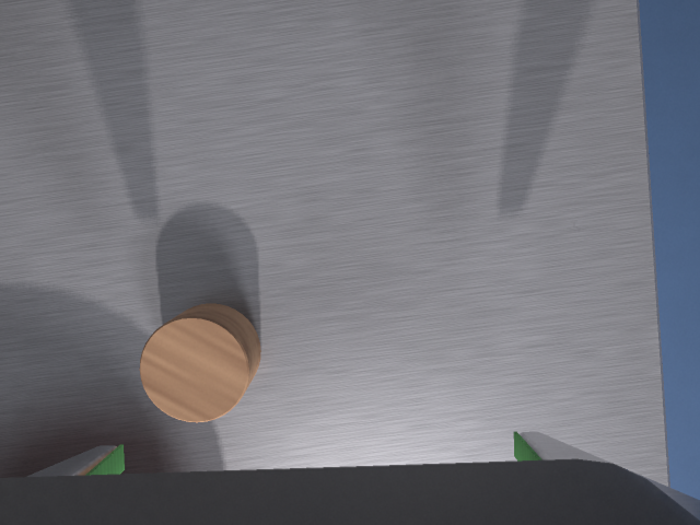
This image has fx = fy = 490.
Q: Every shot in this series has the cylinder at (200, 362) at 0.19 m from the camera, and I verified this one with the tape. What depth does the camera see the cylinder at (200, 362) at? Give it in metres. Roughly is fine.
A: 0.19
